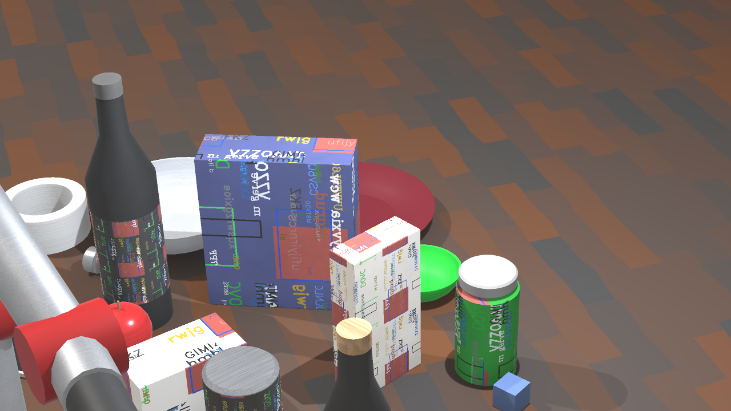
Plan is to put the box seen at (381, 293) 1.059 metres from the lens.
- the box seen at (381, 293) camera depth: 1.325 metres.
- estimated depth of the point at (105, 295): 1.471 metres.
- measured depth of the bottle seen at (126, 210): 1.395 metres.
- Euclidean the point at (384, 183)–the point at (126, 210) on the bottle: 0.431 metres.
